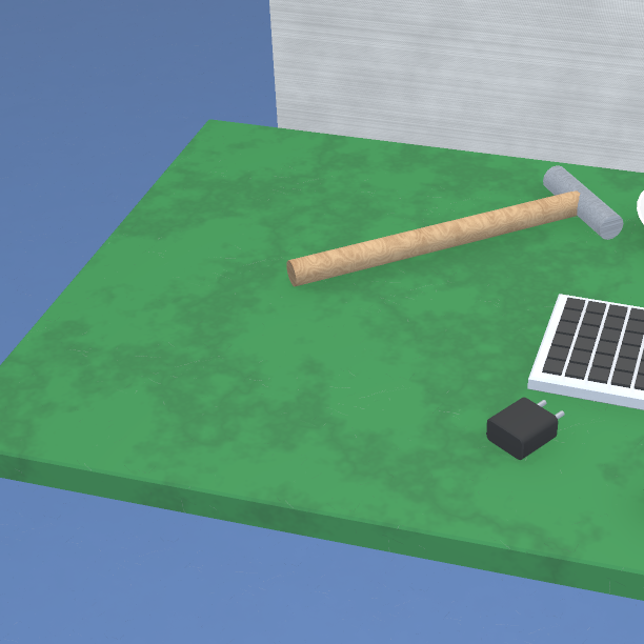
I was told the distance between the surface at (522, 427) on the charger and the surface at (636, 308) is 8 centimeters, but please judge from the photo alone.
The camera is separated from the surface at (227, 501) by 95 centimeters.
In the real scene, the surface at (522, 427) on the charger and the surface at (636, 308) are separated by 20 centimeters, point to point.
